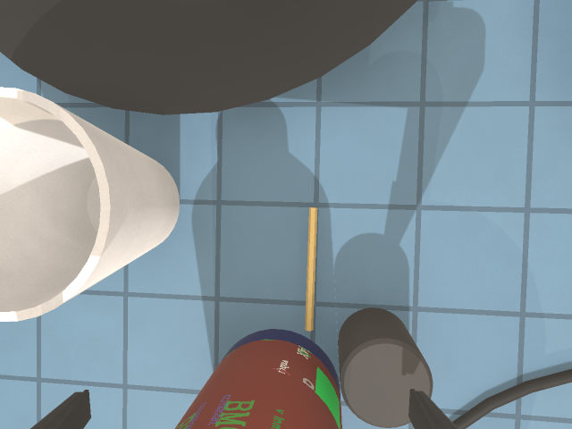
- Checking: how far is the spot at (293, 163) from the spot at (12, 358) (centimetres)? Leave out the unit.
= 18
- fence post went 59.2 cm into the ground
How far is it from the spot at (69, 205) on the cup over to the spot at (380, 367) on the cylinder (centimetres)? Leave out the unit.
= 15.5
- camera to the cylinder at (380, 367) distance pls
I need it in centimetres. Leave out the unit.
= 14.7
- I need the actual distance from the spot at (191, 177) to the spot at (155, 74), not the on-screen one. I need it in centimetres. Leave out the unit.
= 4.9
